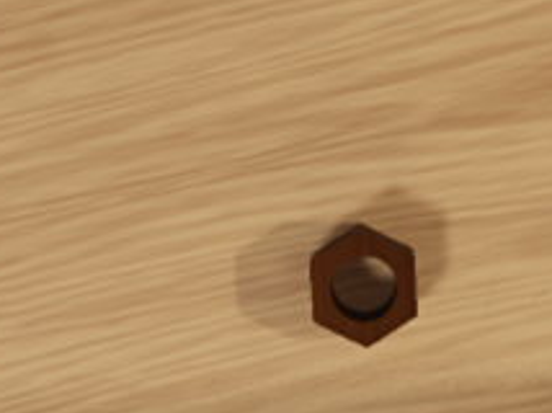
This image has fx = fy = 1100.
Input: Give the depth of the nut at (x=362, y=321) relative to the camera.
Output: 10.6 inches.
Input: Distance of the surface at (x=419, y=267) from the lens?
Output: 11 inches.
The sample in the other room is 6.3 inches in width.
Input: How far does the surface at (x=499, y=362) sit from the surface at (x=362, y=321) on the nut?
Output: 1.6 inches.
